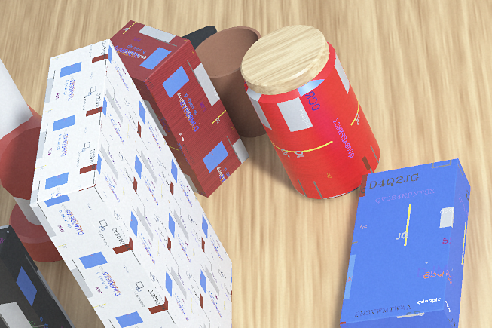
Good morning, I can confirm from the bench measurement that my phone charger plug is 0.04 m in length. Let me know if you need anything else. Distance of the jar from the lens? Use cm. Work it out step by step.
Physical size ≈ 16.5 cm
Edges: (271, 33), (350, 192)
Size in pixels = √((350 − 271)² + (192 − 33)²) = 178 px
Focal length ≈ 1840 px
Depth = focal length × physical size / size in pixels = 1840 × 16.5 / 178 = 170.6 cm
